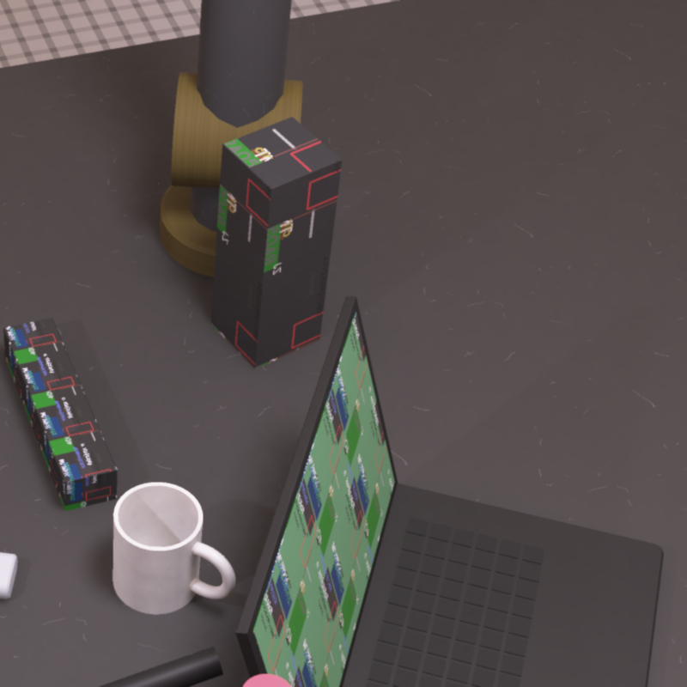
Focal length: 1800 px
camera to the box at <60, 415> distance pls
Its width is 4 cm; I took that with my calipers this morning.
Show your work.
True size ~ 4.0 cm (your figure)
Edges: (31, 424), (88, 402)
Size in pixels = sqrt((88 - 31)**2 + (424 - 402)**2) = 61 px
Depth = focal length * true size / size in pixels = 1800 * 4.0 / 61 = 118.0 cm
